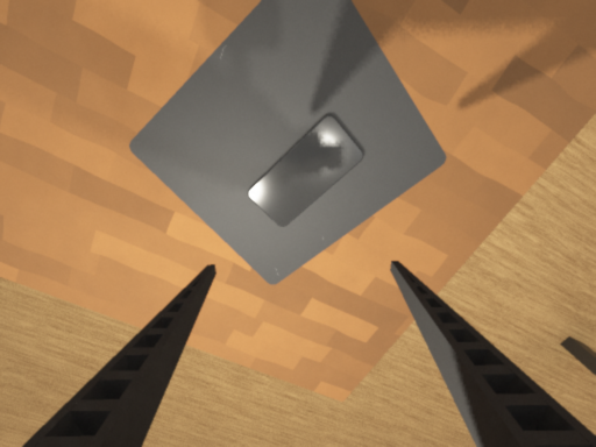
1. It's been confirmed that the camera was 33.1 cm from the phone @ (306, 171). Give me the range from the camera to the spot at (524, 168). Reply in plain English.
It's 33.8 cm away.
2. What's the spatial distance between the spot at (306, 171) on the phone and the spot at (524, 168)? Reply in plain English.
27.1 cm
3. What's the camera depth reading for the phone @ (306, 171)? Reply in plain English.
That's 33.1 cm.
